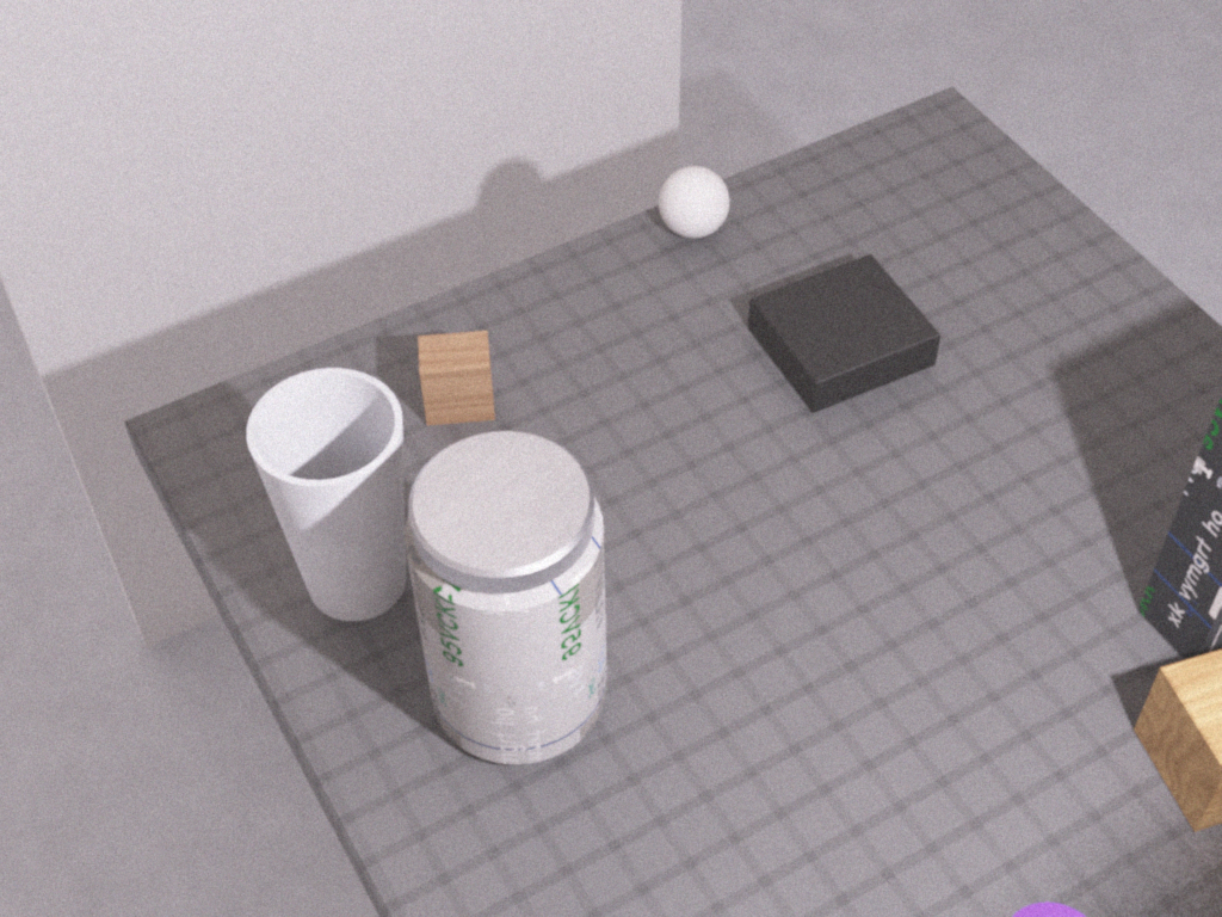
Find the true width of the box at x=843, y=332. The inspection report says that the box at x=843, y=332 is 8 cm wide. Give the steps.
Real size = 8.0 cm (as stated)
There's nothing to calculate: the width is 8.0 cm.
